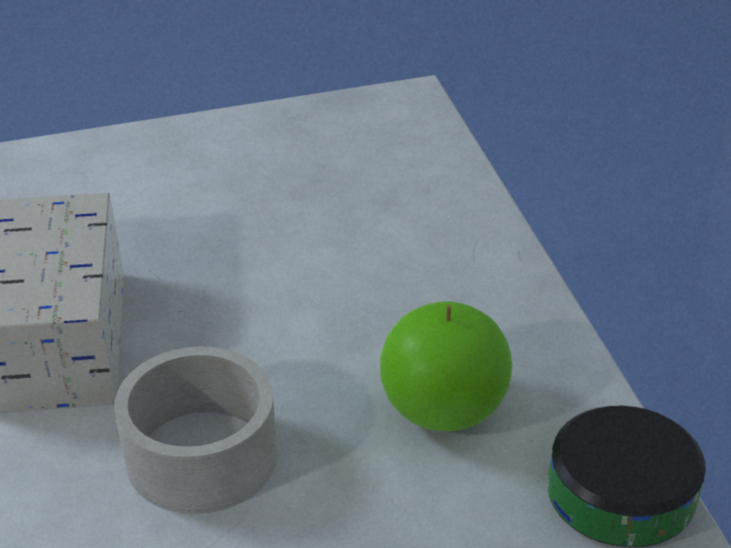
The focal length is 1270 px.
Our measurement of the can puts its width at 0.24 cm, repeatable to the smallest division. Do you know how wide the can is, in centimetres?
0.24 cm can't be right. It looks like about 8.2 cm.
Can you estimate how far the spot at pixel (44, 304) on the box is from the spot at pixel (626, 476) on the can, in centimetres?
35.4 cm
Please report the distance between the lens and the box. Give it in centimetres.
75.8 cm
